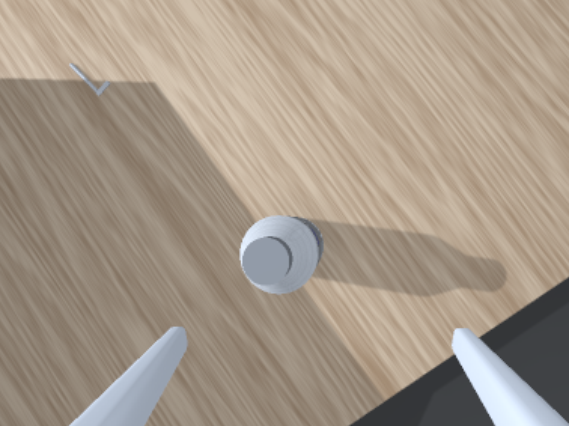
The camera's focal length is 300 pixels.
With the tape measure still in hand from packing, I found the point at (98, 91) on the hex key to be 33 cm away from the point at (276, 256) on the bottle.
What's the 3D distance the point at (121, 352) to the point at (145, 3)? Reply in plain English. It comes to 41.7 cm.
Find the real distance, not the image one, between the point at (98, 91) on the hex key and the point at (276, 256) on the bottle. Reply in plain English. It's 33 cm.
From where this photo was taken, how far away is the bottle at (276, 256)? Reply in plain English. That's 20.5 cm.
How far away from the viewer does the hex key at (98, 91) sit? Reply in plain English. The depth is 38.7 cm.
